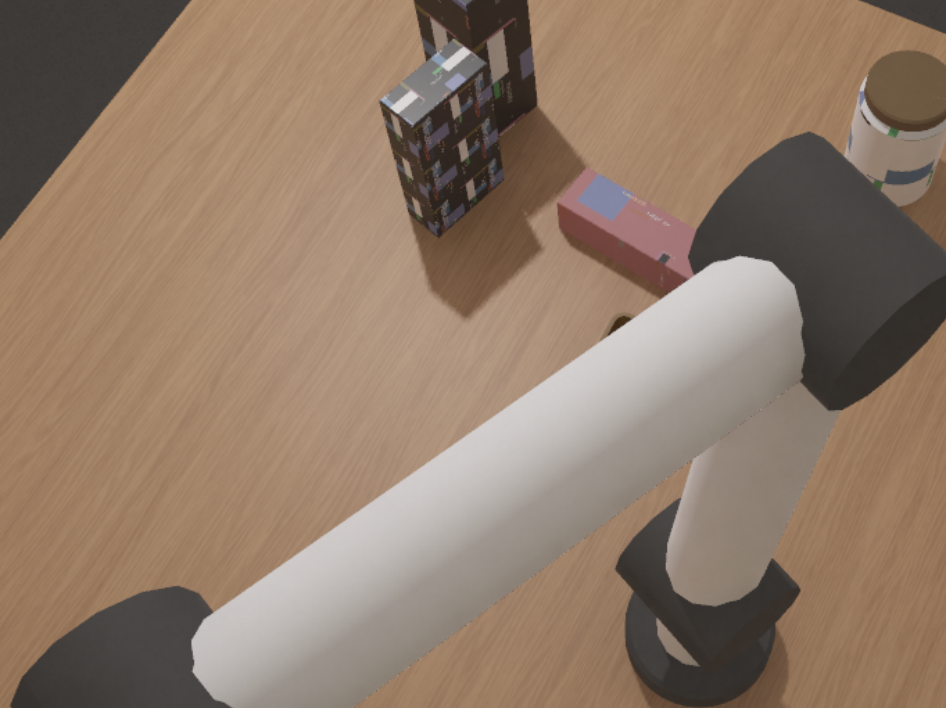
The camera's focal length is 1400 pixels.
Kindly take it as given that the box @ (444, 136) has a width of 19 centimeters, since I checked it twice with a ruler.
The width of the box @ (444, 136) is 19 centimeters.
